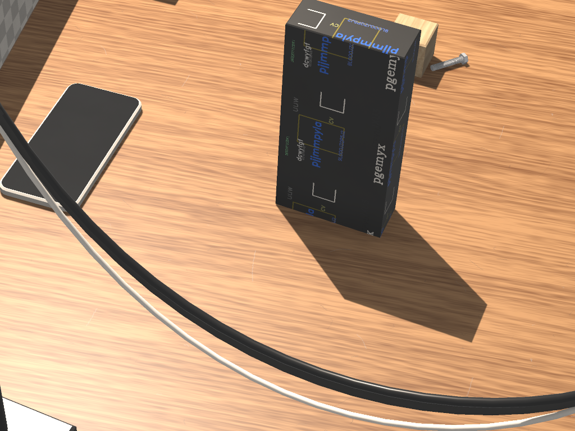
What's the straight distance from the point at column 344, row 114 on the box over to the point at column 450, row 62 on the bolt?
~26.1 cm
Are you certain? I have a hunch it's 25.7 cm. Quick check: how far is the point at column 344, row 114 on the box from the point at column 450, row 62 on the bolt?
~26.1 cm
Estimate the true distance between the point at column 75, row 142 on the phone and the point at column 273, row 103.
~18.2 cm
